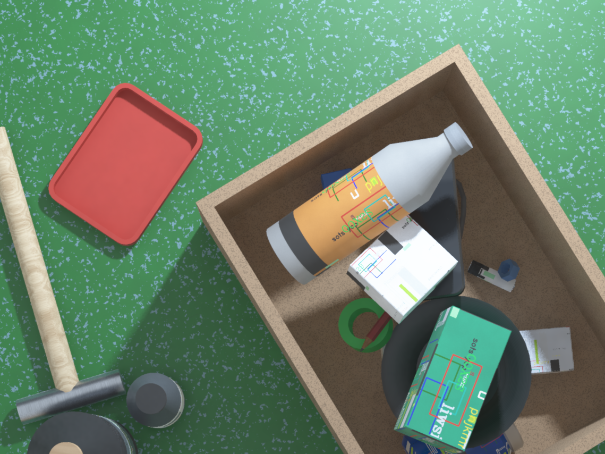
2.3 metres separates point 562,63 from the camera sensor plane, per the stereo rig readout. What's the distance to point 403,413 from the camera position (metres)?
2.12 metres
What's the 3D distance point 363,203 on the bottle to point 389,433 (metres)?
0.28 metres
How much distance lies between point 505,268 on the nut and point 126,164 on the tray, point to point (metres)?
0.41 metres
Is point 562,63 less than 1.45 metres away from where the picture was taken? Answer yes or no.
no
